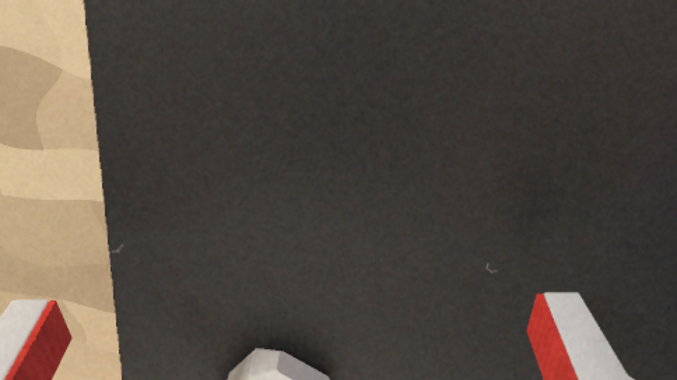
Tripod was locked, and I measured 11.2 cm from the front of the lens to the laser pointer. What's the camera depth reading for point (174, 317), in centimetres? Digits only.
16.8
